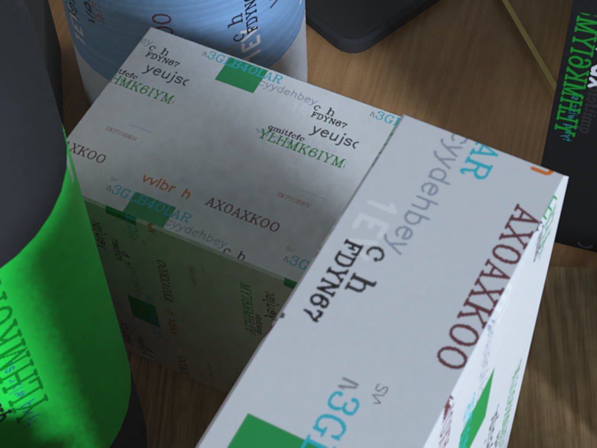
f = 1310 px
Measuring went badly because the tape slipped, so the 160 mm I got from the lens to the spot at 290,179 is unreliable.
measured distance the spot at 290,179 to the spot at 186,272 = 41 mm
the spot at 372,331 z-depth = 242 mm
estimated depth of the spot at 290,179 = 380 mm
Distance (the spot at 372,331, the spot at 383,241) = 20 mm
